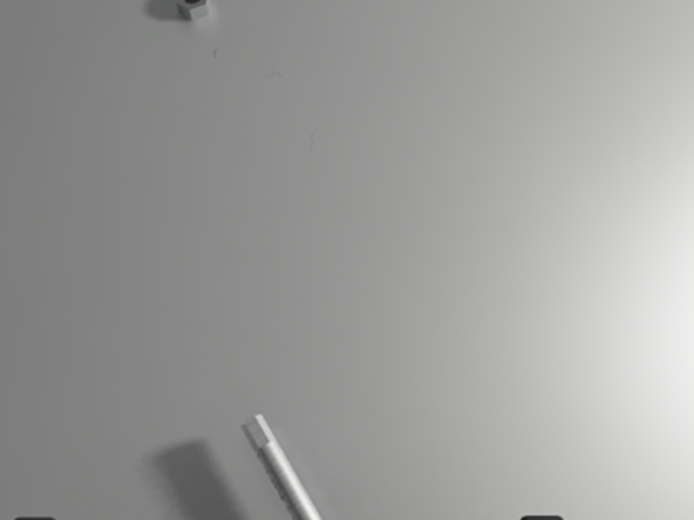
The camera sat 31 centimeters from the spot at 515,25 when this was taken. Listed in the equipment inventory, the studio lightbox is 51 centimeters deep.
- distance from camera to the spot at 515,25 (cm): 31
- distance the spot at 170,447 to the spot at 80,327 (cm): 6
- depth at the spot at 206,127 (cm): 29
